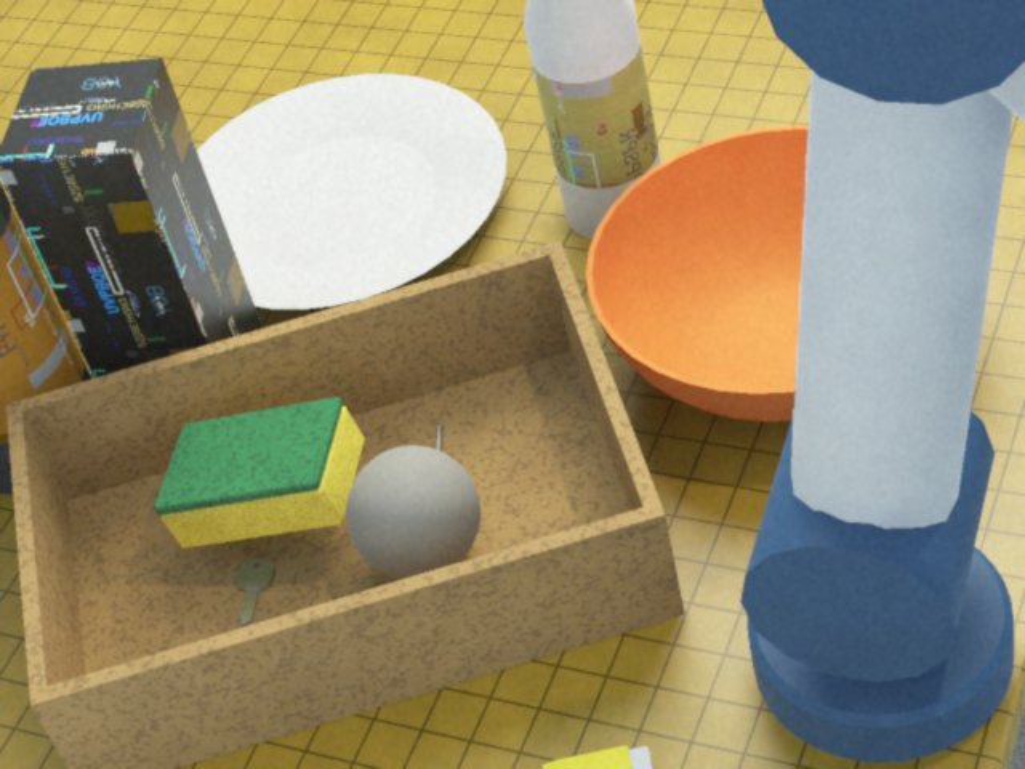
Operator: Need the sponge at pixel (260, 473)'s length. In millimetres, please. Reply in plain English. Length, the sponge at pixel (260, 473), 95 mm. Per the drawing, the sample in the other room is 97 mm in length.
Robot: 95 mm.
